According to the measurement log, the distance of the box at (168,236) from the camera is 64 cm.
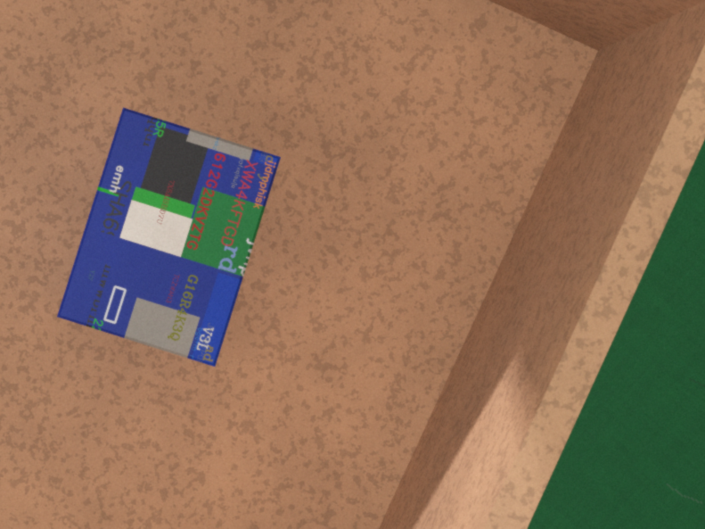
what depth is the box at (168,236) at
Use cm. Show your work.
Depth = 64.0 cm (given)
No estimate is needed, so the answer is 64.0 cm.
